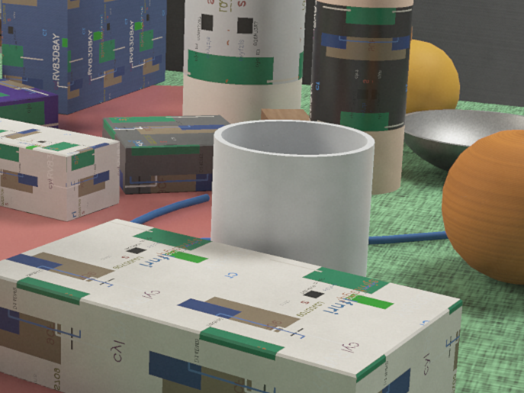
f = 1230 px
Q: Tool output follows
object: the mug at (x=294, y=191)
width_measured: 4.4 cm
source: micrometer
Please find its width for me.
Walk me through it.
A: Actual size ≈ 4.4 cm, as given
Answer: 4.4 cm
